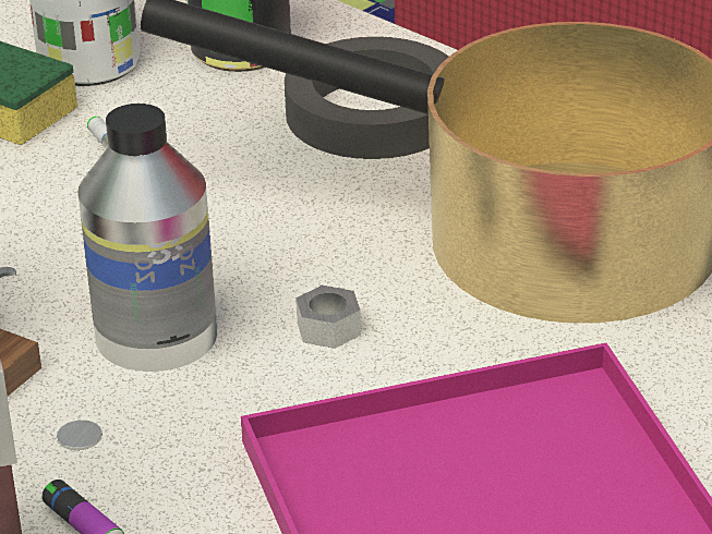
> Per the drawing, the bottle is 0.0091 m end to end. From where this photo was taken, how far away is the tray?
approx. 1.09 m
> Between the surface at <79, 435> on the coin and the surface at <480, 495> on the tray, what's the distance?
approx. 0.21 m
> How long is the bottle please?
That 0.0091 m doesn't fit this picture. I'd estimate 0.143 m.
